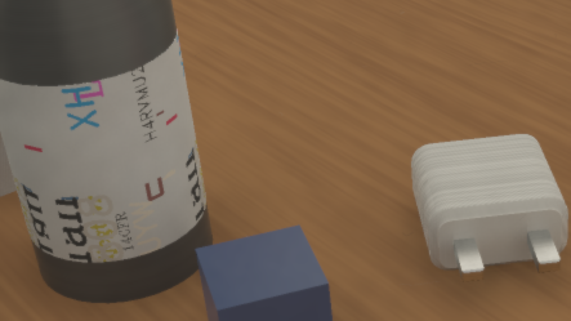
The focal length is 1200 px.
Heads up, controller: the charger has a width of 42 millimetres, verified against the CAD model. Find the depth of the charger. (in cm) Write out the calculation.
Real size = 4.2 cm (given)
Opposite edges: (420, 216), (562, 199)
Size in pixels = sqrt((562 - 420)^2 + (216 - 199)^2) = 143 px
Distance = focal length * real size / size in pixels = 1200 * 4.2 / 143 = 35.2 cm
